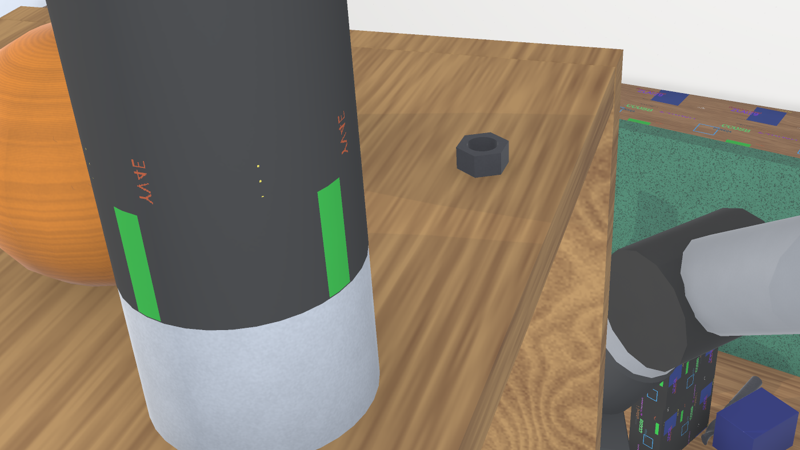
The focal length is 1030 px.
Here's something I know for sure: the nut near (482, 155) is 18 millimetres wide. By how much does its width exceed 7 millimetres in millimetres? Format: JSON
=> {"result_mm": 11}
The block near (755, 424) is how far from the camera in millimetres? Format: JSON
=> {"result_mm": 1025}
